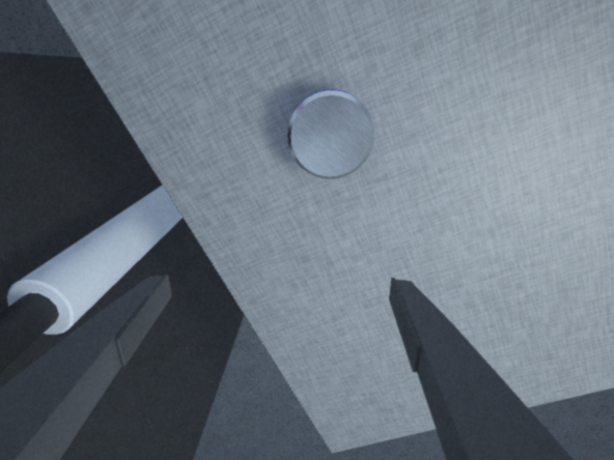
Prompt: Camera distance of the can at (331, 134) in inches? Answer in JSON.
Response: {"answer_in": 13.3}

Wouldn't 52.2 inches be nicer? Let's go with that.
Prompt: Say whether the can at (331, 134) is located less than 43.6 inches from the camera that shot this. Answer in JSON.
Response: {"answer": true}

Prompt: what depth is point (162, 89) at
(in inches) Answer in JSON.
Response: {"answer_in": 14.3}

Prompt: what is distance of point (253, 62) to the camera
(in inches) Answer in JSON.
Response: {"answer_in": 13.7}

